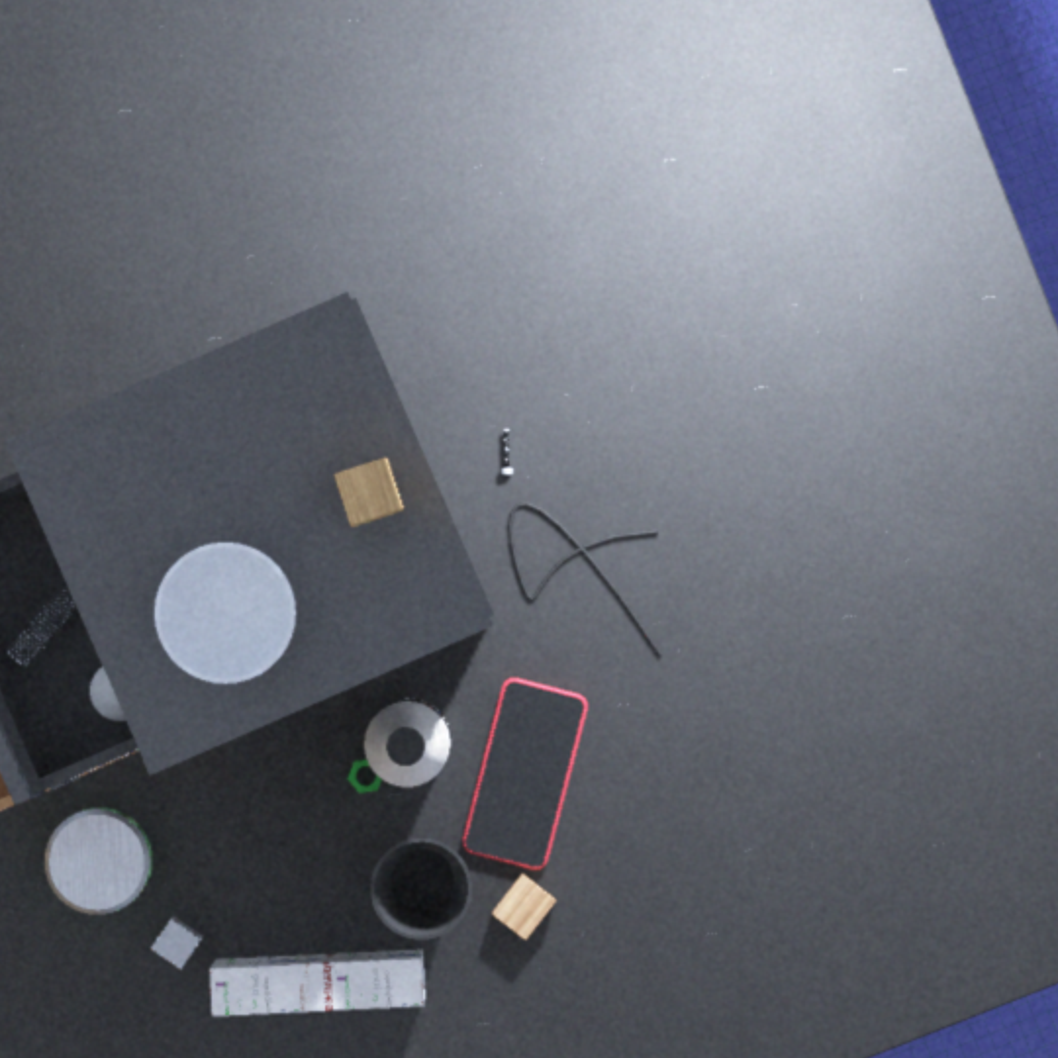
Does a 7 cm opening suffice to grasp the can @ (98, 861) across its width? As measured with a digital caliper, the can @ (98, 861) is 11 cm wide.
No
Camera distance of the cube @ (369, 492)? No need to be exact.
About 343 cm
